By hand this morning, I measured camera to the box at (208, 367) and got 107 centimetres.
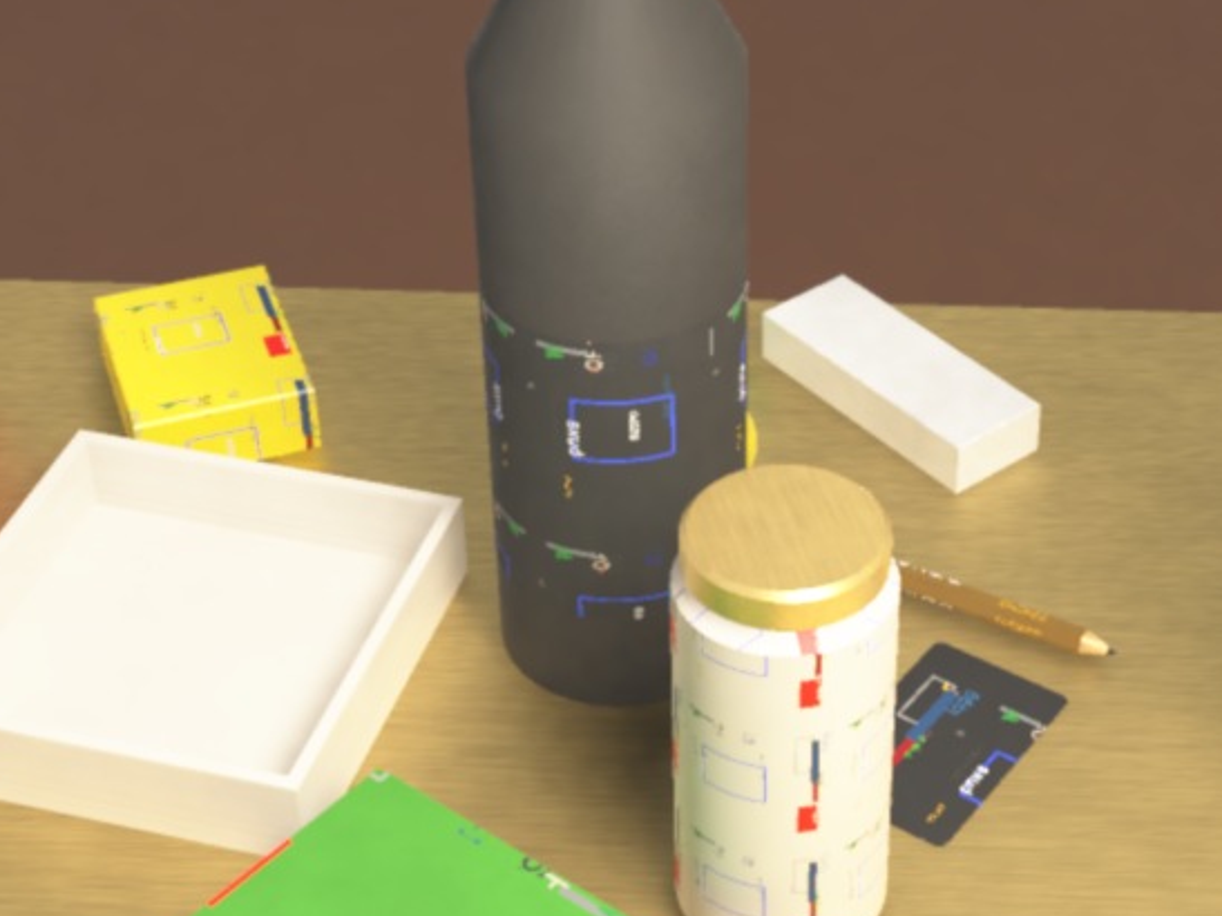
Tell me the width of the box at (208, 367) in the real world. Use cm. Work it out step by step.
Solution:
Distance ~ 107.0 cm (as stated)
Endpoints: (114, 391), (298, 355)
Size in the image = sqrt((298 - 114)**2 + (391 - 355)**2) = 187 px
Focal length ~ 2780 px
Physical size = distance * size in the image / focal length = 107.0 * 187 / 2780 = 7.2 cm
